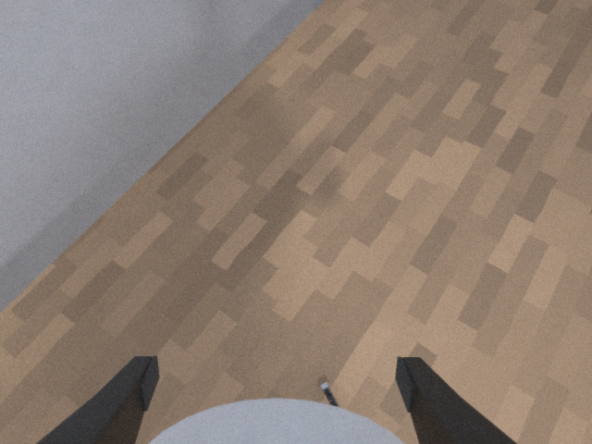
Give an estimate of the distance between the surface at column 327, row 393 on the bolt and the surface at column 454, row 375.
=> 93 mm.
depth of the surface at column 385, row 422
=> 313 mm.
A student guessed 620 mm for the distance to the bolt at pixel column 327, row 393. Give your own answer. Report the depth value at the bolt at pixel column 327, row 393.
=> 315 mm.
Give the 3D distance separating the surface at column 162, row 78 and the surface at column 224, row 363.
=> 573 mm.
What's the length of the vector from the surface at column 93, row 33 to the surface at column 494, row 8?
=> 504 mm.
